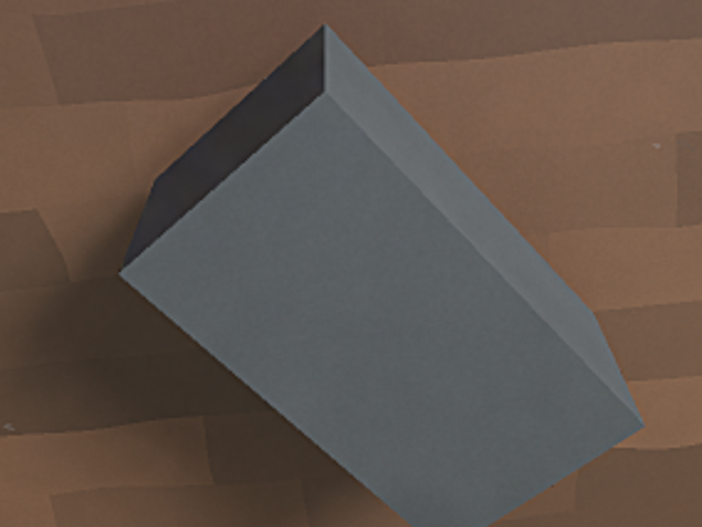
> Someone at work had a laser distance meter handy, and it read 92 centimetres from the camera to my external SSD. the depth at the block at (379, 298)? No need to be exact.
16 centimetres.
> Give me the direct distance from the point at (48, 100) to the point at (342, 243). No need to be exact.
7 centimetres.
